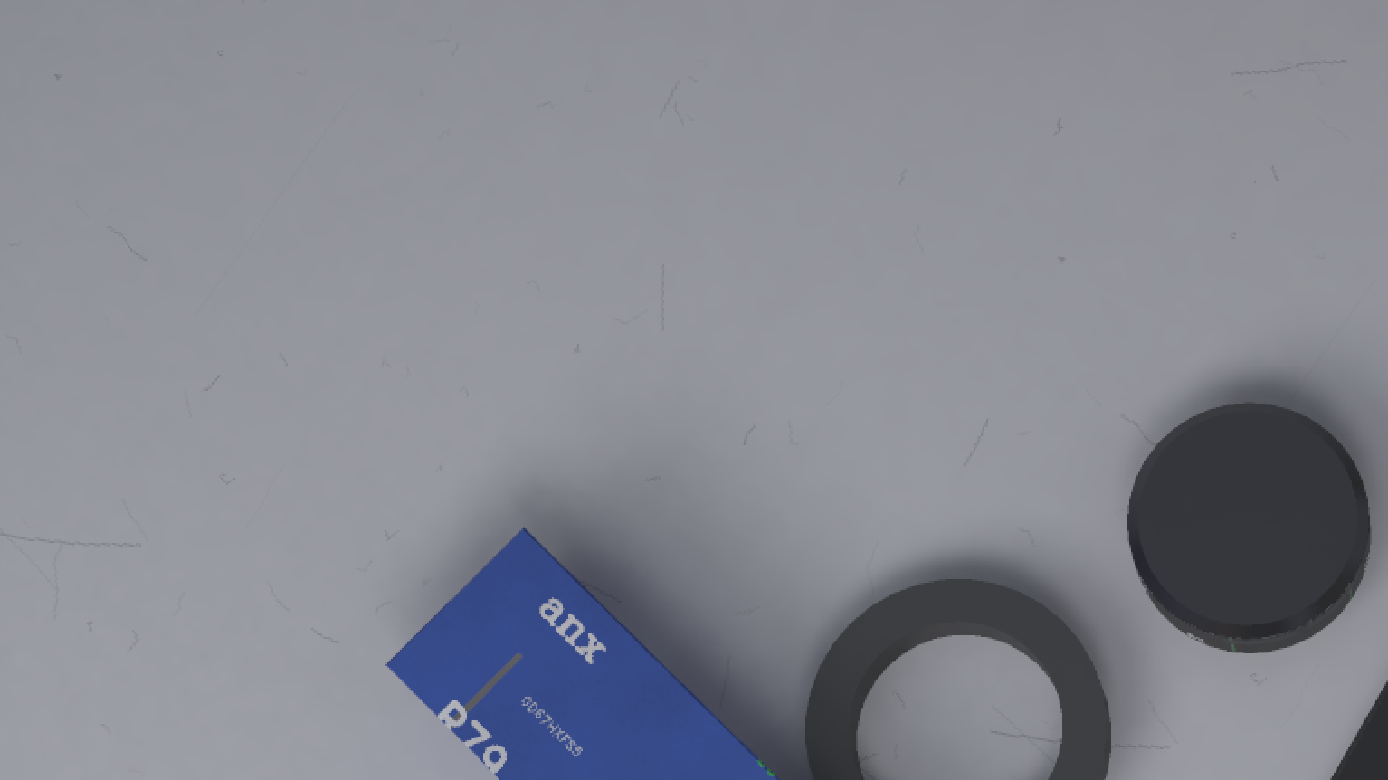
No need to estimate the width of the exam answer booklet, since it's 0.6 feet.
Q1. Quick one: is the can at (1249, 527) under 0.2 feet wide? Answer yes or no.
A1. no

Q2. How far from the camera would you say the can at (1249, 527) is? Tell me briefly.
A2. The z-distance from the camera to the can at (1249, 527) is 5.8 feet.

